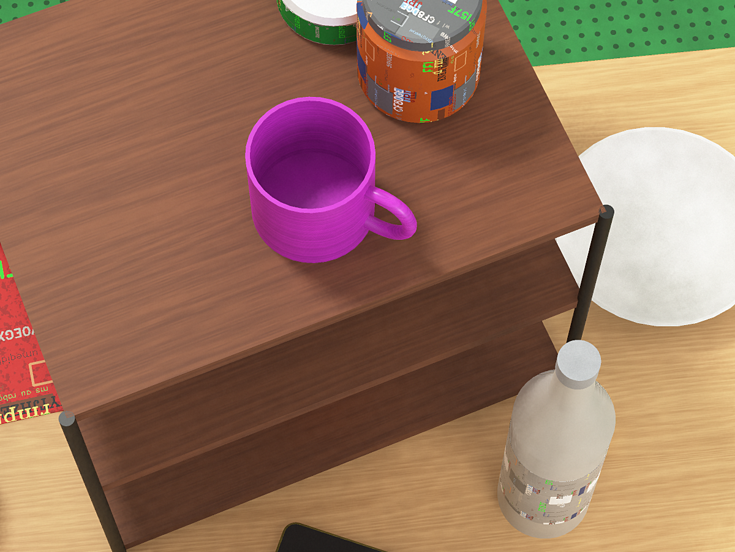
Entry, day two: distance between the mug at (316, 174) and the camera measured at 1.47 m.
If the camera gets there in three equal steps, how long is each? That comes to 0.49 m.
